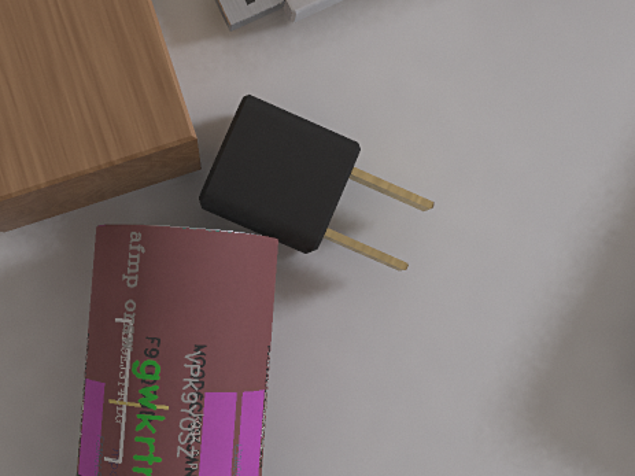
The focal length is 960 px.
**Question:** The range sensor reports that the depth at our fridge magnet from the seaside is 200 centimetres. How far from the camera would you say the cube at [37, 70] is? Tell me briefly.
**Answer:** Its depth is about 15 centimetres.

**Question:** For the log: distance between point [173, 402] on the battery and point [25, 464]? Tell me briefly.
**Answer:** I'd say 4.7 centimetres.

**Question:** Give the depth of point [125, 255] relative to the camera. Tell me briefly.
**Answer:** Maybe 16 centimetres.

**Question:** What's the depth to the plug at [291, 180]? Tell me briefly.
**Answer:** Approximately 17.7 centimetres.

